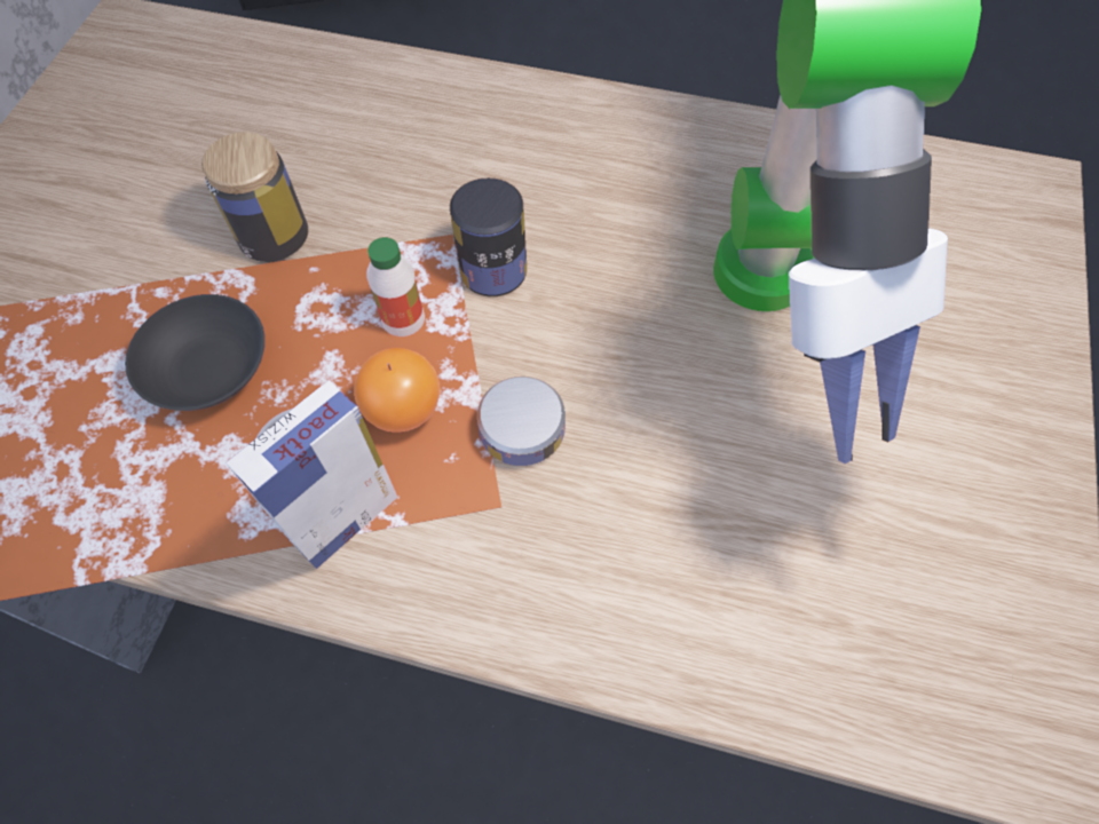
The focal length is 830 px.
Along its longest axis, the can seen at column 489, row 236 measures 124 millimeters.
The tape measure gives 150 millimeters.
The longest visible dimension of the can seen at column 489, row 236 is 150 millimeters.
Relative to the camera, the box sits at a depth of 790 millimeters.
